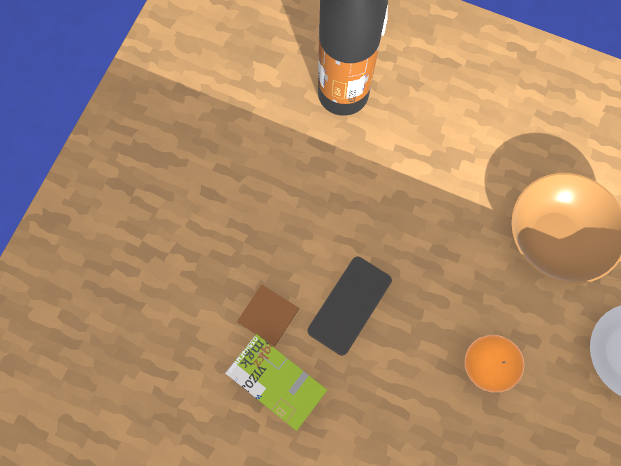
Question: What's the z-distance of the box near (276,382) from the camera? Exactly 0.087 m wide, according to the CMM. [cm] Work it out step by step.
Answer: Real size ≈ 8.7 cm (your figure)
Endpoints: (260, 402), (292, 362)
Apparent size = sqrt((292 - 260)^2 + (402 - 362)^2) = 51 px
Focal length ≈ 550 px
Distance from the camera = focal length * real size / apparent size = 550 * 8.7 / 51 = 93.8 cm
